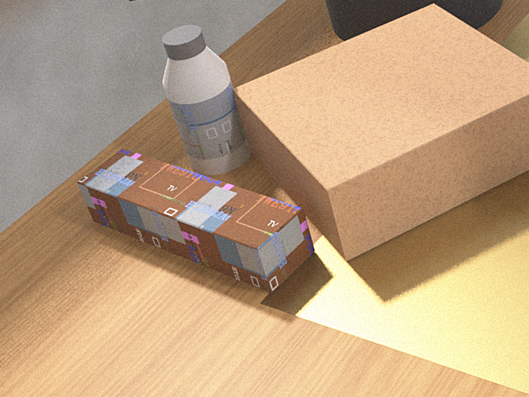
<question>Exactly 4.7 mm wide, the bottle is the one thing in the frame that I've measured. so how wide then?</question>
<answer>4.7 mm can't be right. It looks like about 4.7 centimetres.</answer>
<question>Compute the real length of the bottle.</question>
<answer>11.8 centimetres</answer>
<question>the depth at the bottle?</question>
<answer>78.9 centimetres</answer>
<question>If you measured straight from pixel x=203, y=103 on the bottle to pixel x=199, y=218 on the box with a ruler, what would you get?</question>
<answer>11 centimetres</answer>
